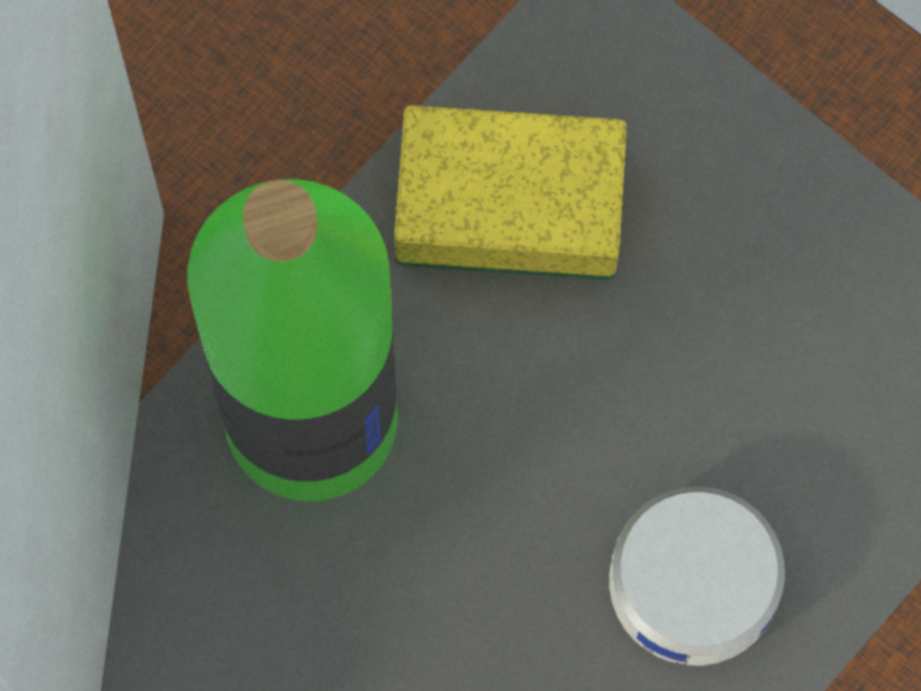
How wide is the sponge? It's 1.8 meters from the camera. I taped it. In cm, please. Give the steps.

Distance from the camera ≈ 180.0 cm (given)
Opposite edges: (399, 185), (622, 200)
Apparent span = √((622 − 399)² + (200 − 185)²) = 224 px
Focal length ≈ 3070 px
Physical span = distance from the camera × apparent span / focal length = 180.0 × 224 / 3070 = 13.1 cm
